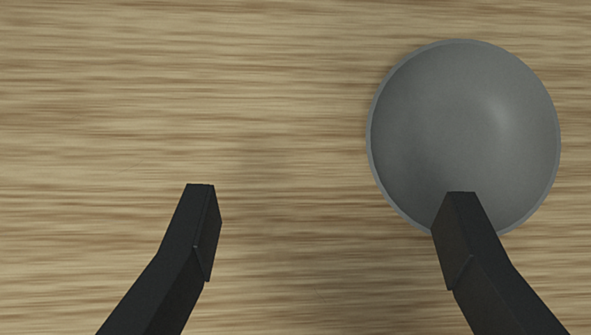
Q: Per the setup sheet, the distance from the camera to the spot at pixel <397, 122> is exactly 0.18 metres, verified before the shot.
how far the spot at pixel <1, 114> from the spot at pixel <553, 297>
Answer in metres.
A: About 0.287 metres
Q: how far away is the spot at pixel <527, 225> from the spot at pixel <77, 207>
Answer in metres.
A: About 0.224 metres
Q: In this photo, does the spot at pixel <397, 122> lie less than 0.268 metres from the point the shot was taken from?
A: Yes
